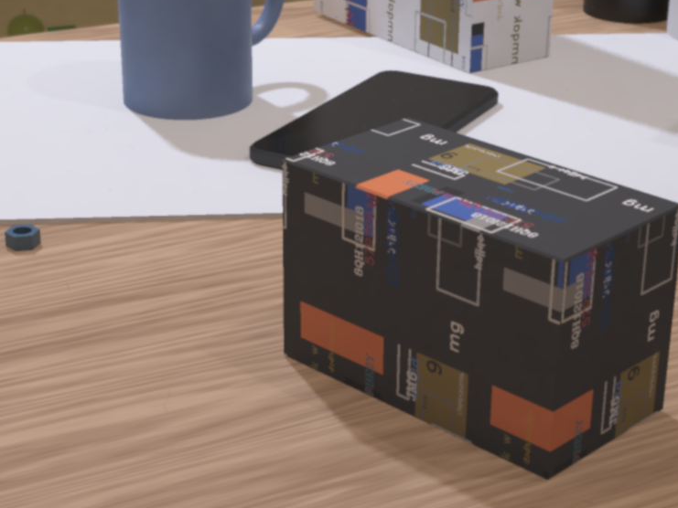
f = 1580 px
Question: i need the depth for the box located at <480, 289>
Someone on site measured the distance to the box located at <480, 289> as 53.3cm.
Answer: 53.3cm

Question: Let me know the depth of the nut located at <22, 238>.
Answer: ~70.9cm

